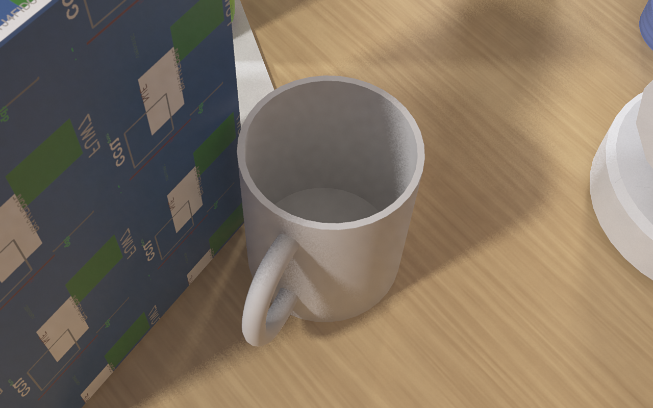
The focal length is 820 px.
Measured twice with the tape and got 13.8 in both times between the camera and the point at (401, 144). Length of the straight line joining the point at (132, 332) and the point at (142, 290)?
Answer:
1 in
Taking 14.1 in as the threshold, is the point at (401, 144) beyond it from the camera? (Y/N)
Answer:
N
